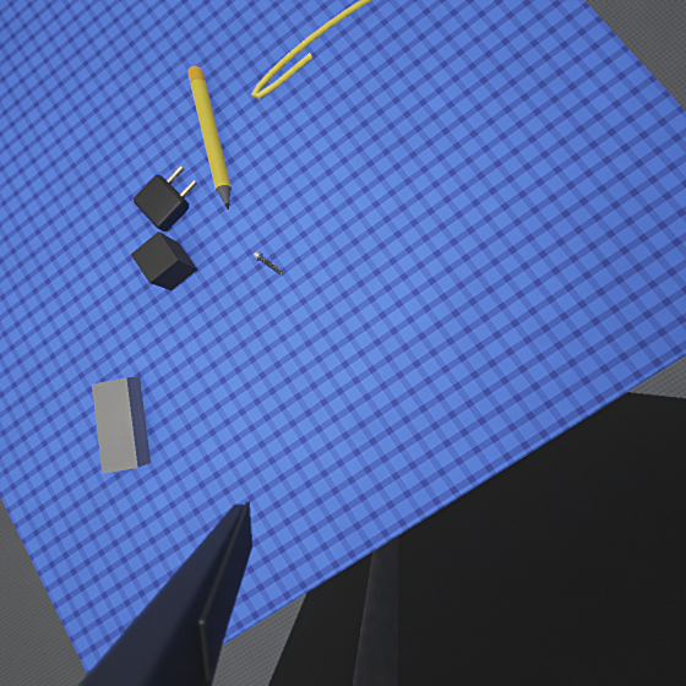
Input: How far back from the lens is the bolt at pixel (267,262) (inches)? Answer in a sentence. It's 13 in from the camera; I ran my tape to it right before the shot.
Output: You said it's 13 in.
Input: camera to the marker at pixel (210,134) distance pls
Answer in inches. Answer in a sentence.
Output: The depth is 13.3 in.
